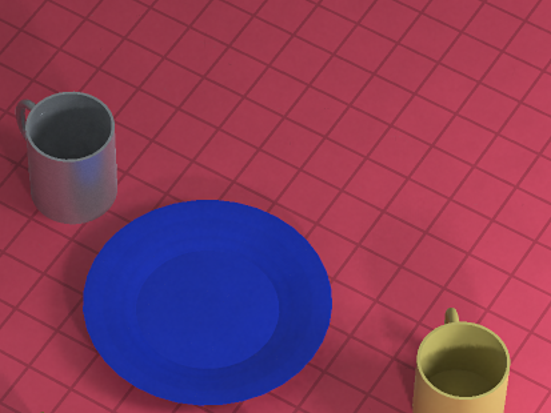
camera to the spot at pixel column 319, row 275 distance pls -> Roughly 3.1 meters from the viewpoint.
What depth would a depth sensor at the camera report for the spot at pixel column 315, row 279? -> Its depth is about 3.1 meters.
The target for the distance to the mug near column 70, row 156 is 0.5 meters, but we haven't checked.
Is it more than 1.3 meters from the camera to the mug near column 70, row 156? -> Yes
